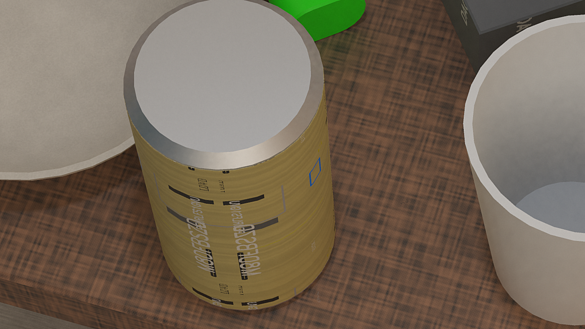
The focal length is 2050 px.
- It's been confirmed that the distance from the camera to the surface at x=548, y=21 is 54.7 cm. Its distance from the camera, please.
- 54.7 cm
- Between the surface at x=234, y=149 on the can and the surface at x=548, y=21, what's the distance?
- 9.6 cm
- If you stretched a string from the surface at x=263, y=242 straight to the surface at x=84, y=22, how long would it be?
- 12.3 cm
